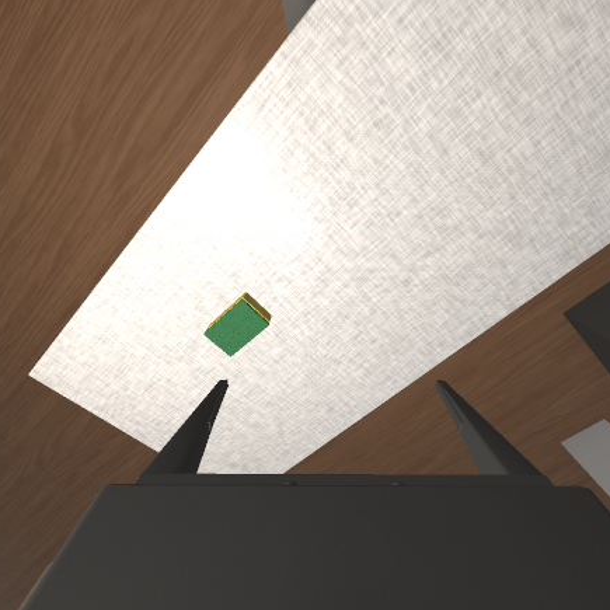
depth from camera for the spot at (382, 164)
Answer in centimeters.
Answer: Depth: 34.5 cm.
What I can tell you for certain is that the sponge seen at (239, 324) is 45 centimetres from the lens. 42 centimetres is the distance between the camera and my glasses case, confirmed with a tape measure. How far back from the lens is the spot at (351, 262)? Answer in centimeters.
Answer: 42.9 cm from the camera.
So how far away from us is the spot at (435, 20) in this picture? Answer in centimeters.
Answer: The depth is 28.2 cm.
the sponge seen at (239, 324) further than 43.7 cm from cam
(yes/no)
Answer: Yes.
